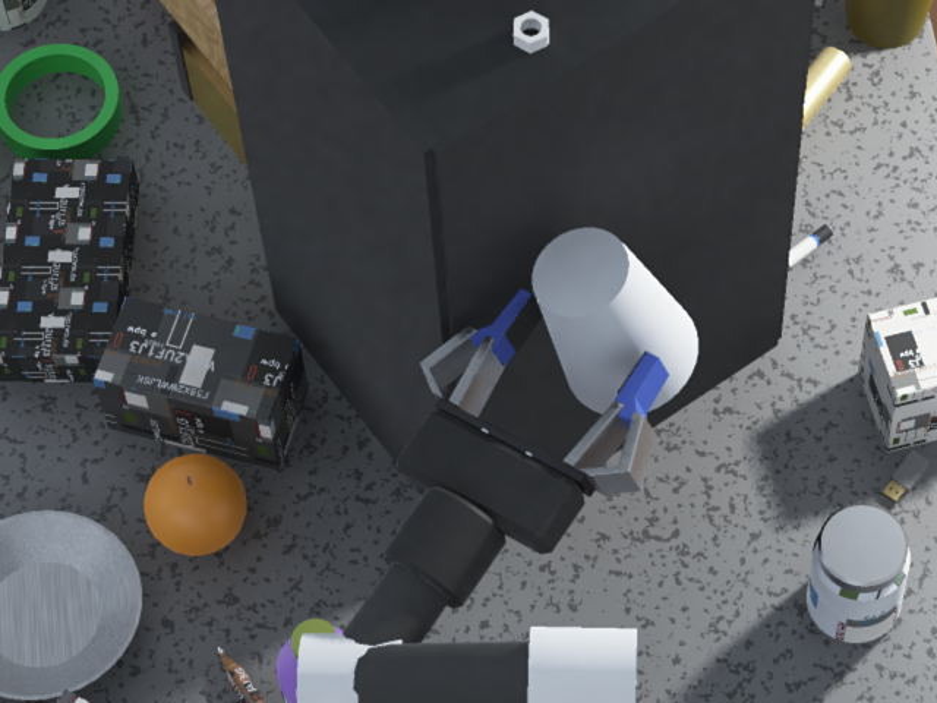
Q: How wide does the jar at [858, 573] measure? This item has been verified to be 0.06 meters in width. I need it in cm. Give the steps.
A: True size = 6.0 cm (your figure)
Answer: 6.0 cm
